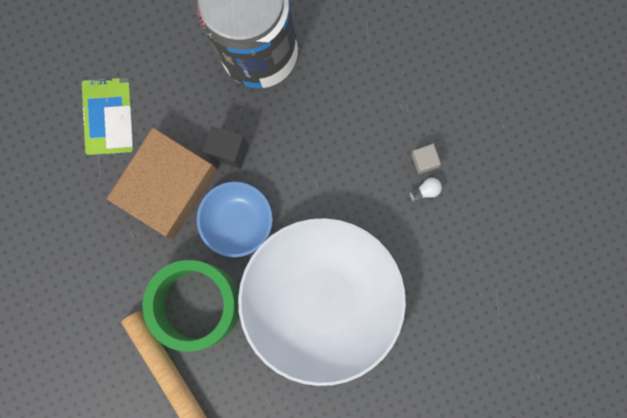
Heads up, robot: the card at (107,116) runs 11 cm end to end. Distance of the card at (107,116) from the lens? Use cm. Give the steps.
True size ≈ 11.0 cm (from the question)
Endpoints: (105, 79), (109, 153)
Apparent size = √((109 − 105)² + (153 − 79)²) = 74 px
Focal length ≈ 710 px
Distance from the camera = focal length × true size ÷ apparent size = 710 × 11.0 ÷ 74 = 105.5 cm
